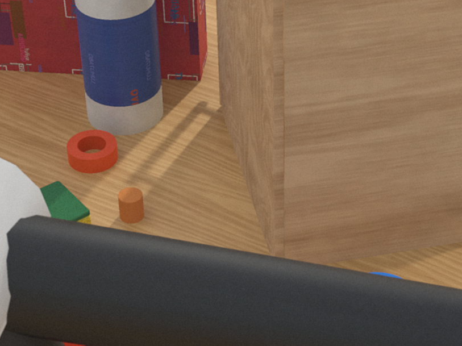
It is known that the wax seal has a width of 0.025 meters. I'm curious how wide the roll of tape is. The width of the roll of tape is 0.05 meters.
